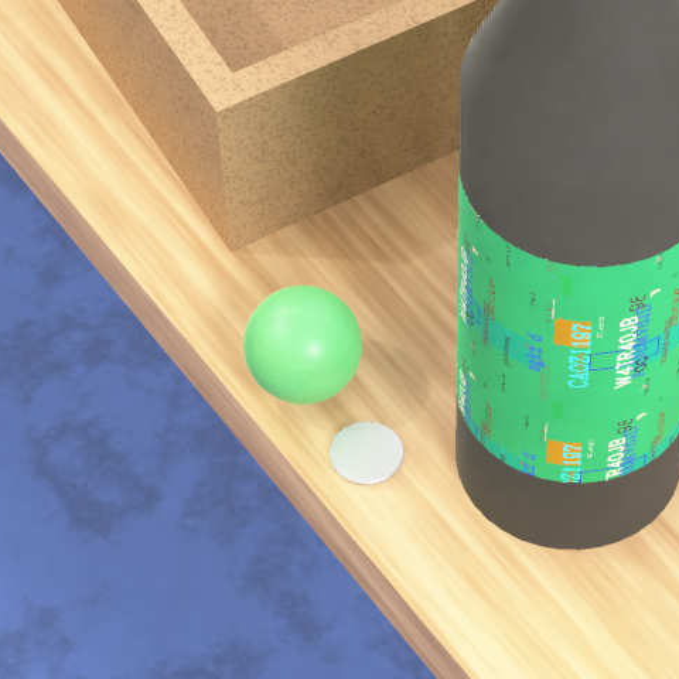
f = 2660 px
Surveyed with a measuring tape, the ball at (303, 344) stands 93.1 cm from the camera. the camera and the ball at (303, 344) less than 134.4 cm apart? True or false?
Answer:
True.
